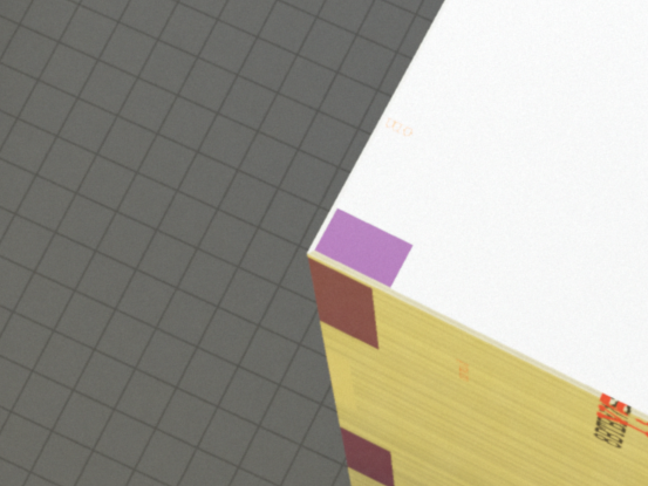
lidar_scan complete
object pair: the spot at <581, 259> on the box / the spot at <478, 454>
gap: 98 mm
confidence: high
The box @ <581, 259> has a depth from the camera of 473 mm.
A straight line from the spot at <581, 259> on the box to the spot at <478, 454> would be 98 mm long.
